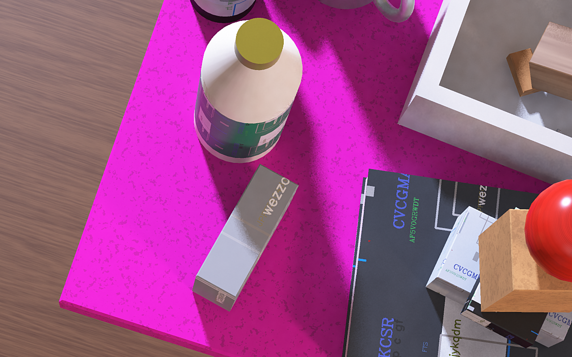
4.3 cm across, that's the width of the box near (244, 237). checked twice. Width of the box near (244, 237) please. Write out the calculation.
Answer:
Actual size = 4.3 cm (from the question)
So the width is 4.3 cm.
